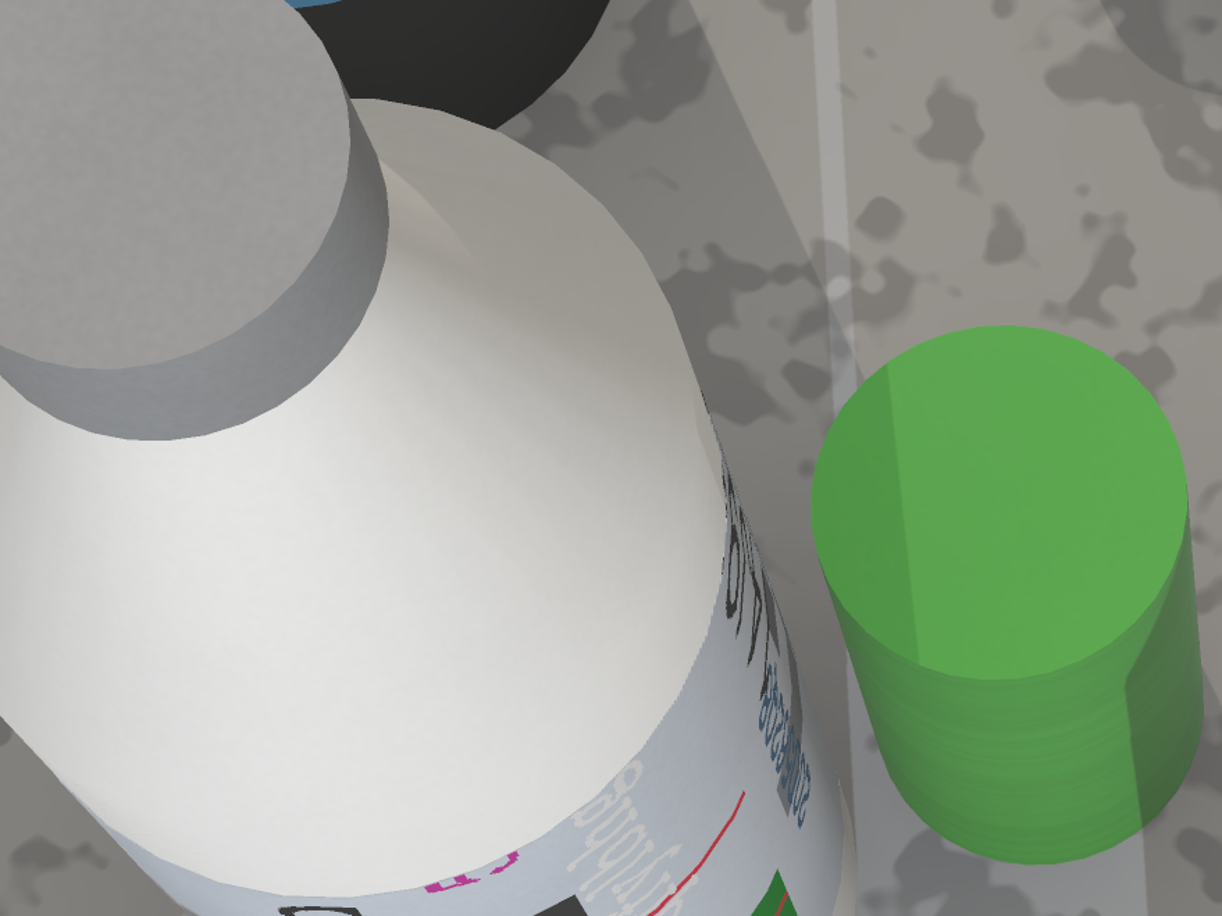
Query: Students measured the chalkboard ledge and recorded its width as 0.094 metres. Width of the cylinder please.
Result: 0.033 metres
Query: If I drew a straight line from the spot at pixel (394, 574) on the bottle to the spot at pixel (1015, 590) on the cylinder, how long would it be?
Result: 0.097 metres
